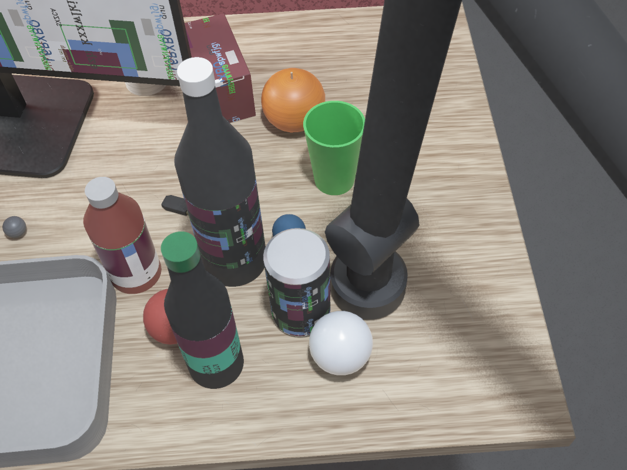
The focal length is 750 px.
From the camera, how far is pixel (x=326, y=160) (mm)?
862
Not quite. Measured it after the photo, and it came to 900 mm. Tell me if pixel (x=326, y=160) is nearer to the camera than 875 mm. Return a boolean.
False
